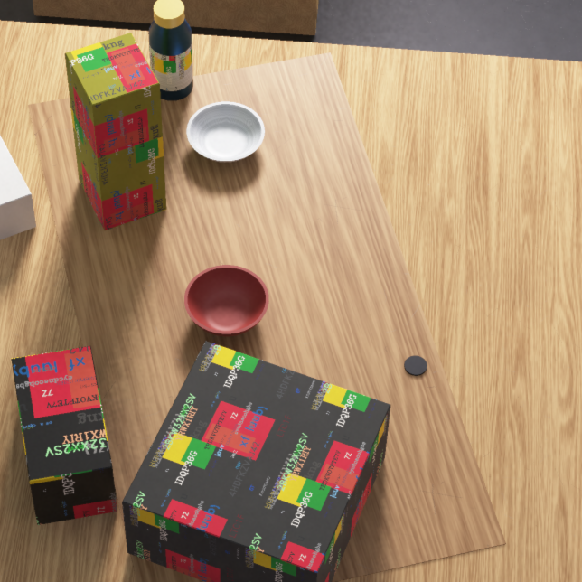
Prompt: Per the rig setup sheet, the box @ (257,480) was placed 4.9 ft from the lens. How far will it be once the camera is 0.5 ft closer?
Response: 4.4 ft

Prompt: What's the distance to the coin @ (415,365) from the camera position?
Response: 5.4 ft

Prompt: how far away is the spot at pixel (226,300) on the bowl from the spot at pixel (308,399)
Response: 0.6 ft

